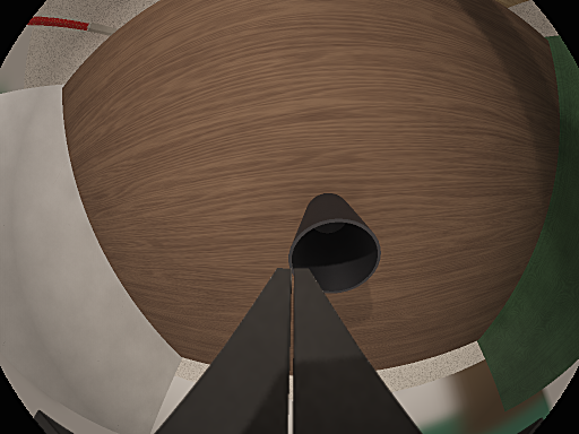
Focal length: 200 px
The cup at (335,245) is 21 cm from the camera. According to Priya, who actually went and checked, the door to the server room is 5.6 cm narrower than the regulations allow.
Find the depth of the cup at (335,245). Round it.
21 cm
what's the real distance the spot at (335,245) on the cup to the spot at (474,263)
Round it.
27 cm
